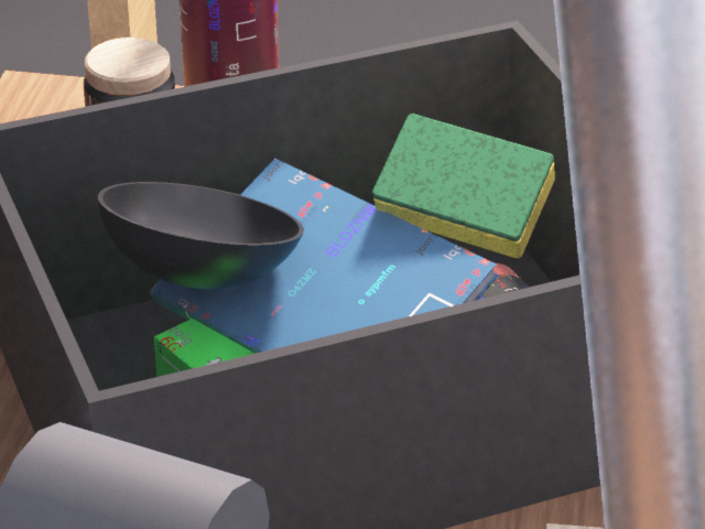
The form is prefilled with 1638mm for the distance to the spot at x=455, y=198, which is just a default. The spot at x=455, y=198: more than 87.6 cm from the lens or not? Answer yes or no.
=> yes
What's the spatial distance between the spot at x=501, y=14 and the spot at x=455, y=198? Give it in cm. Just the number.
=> 245.3
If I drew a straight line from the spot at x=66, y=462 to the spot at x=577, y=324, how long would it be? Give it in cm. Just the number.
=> 52.5
